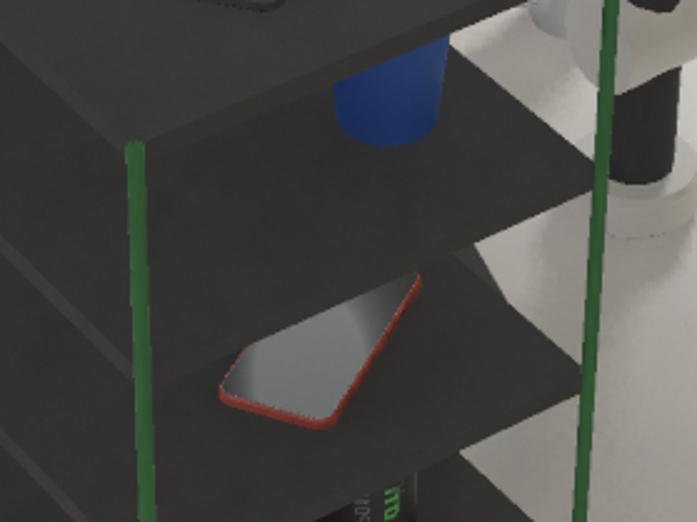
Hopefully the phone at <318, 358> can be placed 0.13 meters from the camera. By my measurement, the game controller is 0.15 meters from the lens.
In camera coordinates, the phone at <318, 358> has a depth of 2.28 meters.
